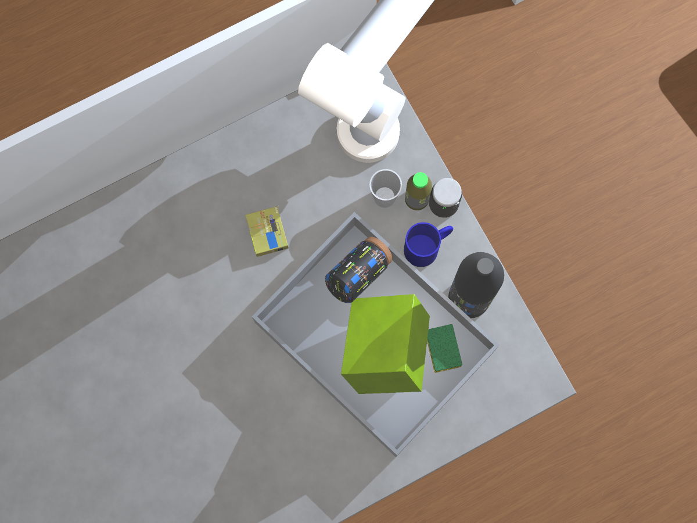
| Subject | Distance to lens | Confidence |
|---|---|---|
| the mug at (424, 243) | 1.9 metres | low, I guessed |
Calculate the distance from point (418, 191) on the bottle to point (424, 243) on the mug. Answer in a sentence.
The Euclidean distance from point (418, 191) on the bottle to point (424, 243) on the mug measures 0.14 metres.
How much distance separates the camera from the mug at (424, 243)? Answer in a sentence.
Measured from the camera, the mug at (424, 243) is 2.46 metres away.
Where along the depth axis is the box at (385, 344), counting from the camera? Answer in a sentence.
The range from the camera to the box at (385, 344) is 2.27 metres.
